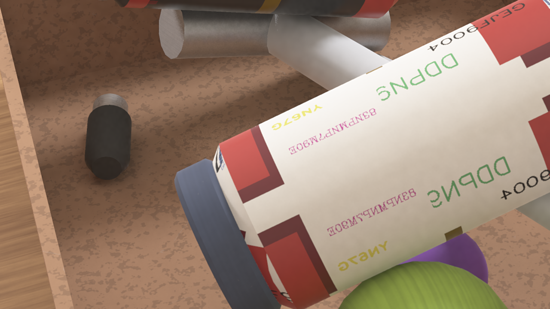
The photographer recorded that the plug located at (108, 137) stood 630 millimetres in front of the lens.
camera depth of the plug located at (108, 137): 630 millimetres
